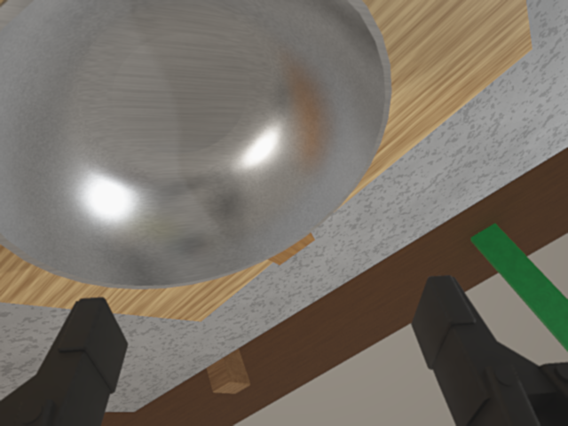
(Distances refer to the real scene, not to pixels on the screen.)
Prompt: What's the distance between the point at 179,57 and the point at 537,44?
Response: My estimate is 9.5 inches.

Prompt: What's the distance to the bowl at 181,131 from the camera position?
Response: 7.5 inches.

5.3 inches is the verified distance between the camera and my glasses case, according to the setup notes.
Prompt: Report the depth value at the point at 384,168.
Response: Depth: 11.5 inches.

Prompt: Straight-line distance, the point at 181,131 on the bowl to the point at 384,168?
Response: Just about 6.5 inches.

